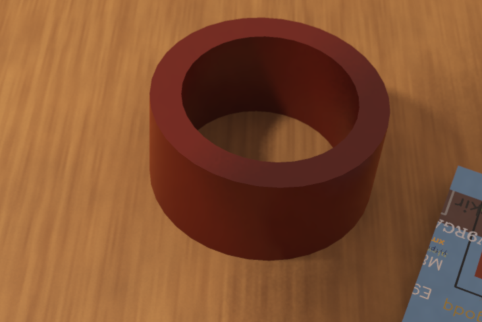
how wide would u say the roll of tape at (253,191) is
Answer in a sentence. Edge to edge, the roll of tape at (253,191) spans 0.098 m.
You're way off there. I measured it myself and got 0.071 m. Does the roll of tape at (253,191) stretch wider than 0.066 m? yes
